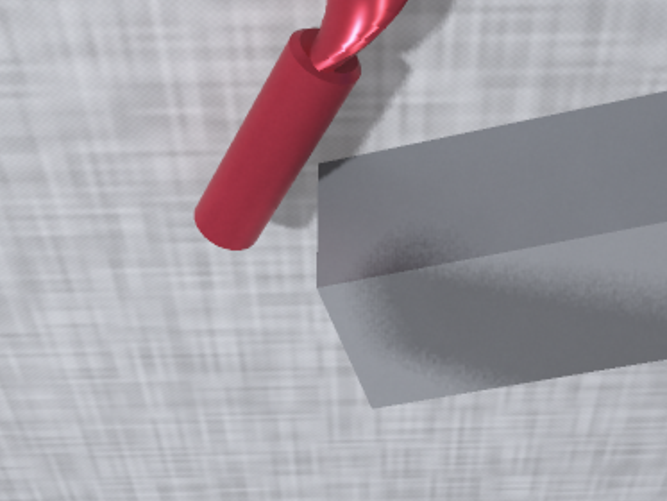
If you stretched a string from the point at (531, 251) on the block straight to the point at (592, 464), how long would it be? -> 109 mm
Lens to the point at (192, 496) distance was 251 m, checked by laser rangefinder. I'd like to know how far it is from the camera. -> Roughly 251 mm. The 251 m figure must have the wrong number or unit.
